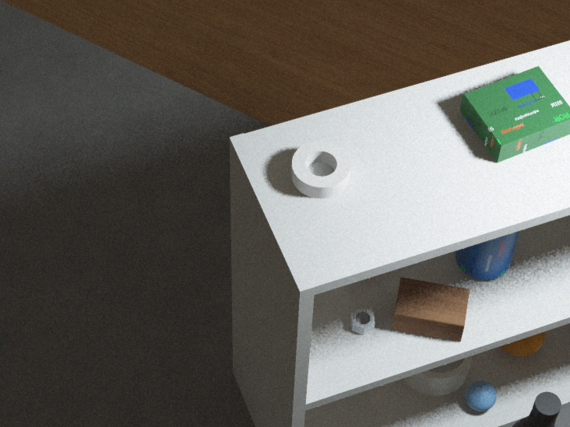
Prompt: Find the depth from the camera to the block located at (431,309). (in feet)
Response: about 5.2ft

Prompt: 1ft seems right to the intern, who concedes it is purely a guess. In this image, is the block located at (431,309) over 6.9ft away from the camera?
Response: no

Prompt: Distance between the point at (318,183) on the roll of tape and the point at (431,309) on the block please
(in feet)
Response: about 0.9ft

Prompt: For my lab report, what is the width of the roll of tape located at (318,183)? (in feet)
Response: about 0.2ft

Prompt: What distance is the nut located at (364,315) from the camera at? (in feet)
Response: about 5.3ft

